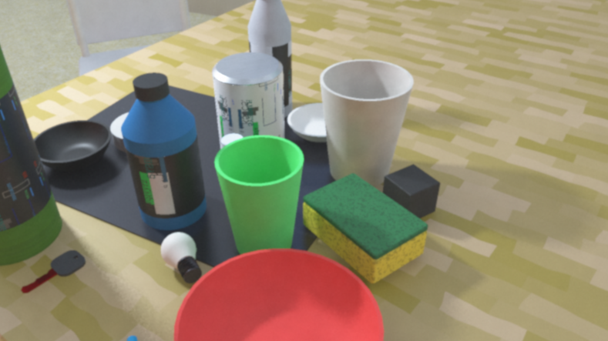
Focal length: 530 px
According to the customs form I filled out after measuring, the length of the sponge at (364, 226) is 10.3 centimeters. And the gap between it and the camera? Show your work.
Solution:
Physical size ≈ 10.3 cm (given)
Endpoints: (323, 187), (409, 262)
Size in the image = √((409 - 323)² + (262 - 187)²) = 114 px
Distance = focal length · physical size / size in the image = 530 · 10.3 / 114 = 47.9 cm
